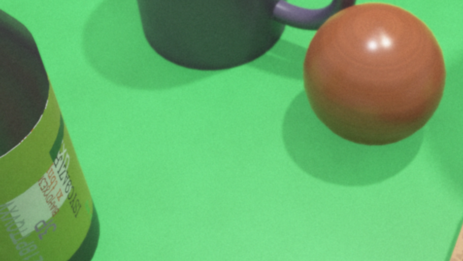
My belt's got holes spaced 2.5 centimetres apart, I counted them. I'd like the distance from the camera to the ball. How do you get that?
Real size: about 5.5 cm
Opposite edges: (303, 74), (446, 74)
Size in the image = 446 - 303 = 143 px
Focal length: about 800 px
Distance = focal length * real size / size in the image = 800 * 5.5 / 143 = 30.8 cm
